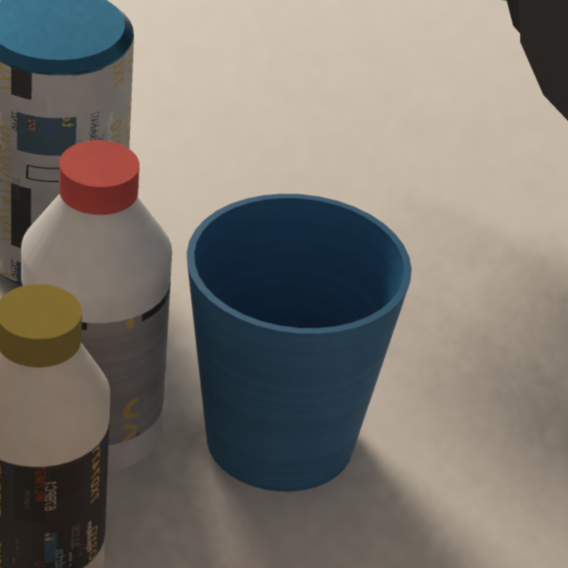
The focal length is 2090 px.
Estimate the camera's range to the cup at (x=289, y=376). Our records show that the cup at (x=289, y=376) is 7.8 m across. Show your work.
7.8 m can't be right, so I'll go by the picture.
True span ≈ 7.8 cm
Edge pixels: (196, 352), (394, 330)
Span in pixels = √((394 − 196)² + (352 − 330)²) = 199 px
Depth = focal length × true span / span in pixels = 2090 × 7.8 / 199 = 81.9 cm
